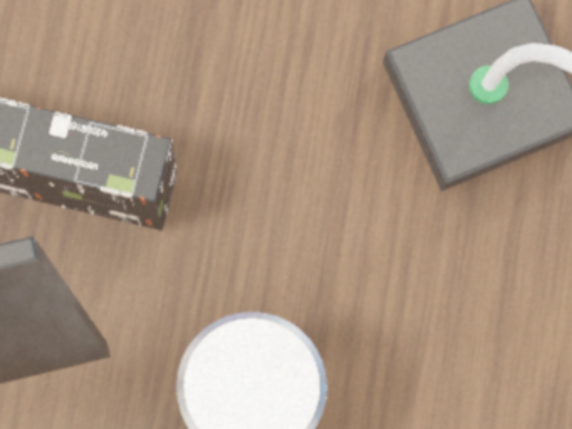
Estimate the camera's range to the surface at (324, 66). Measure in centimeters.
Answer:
97
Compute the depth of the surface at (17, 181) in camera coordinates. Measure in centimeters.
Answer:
90.1
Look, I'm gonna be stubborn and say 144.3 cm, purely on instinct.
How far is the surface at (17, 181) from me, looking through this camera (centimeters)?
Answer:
90.1
